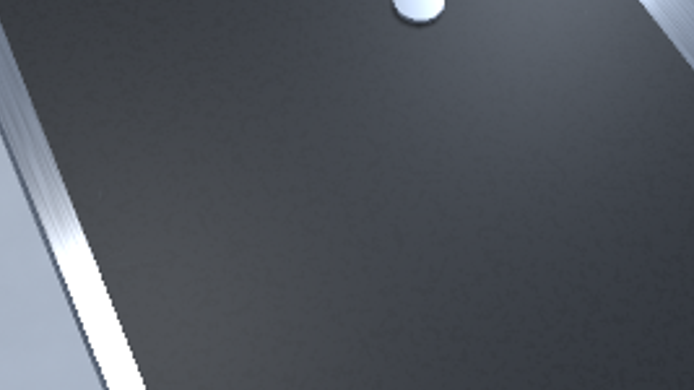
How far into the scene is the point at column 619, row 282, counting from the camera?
0.275 m.
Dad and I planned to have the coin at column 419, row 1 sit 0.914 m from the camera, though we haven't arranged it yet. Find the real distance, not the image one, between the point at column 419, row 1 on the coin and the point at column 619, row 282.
0.128 m.
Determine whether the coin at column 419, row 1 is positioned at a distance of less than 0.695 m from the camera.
Yes.
